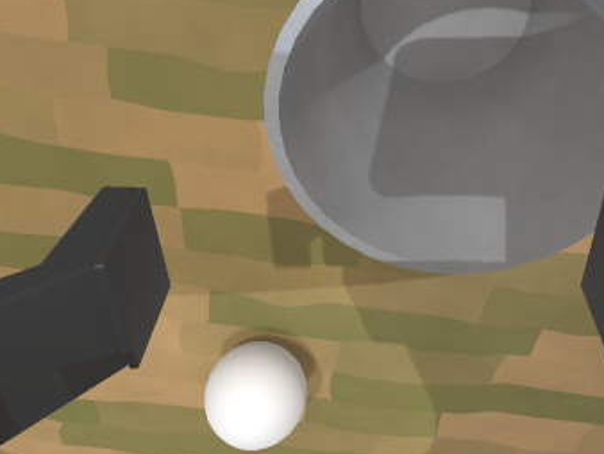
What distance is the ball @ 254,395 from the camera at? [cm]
25.3 cm
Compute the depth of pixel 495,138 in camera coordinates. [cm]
16.2 cm
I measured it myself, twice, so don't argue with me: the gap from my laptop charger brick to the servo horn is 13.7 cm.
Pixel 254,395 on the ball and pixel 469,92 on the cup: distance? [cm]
14.7 cm
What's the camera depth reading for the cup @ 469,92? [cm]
17.9 cm
